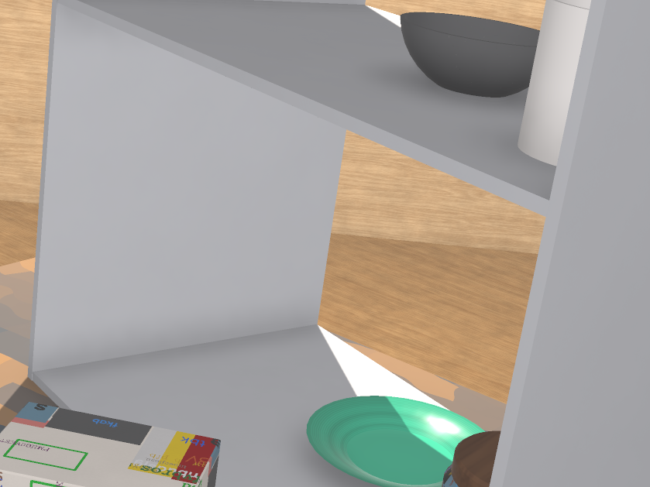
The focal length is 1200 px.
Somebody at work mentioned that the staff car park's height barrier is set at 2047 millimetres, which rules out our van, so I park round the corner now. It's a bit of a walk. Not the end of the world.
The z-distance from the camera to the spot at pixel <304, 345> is 1122 millimetres.
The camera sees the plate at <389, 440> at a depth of 958 millimetres.
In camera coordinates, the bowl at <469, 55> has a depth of 708 millimetres.
